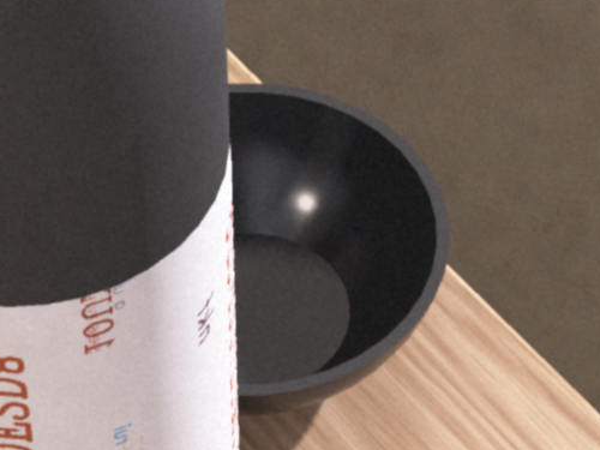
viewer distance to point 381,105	142.8 centimeters
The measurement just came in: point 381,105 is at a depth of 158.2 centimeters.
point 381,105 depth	158.2 centimeters
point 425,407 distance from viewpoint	79.1 centimeters
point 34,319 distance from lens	60.3 centimeters
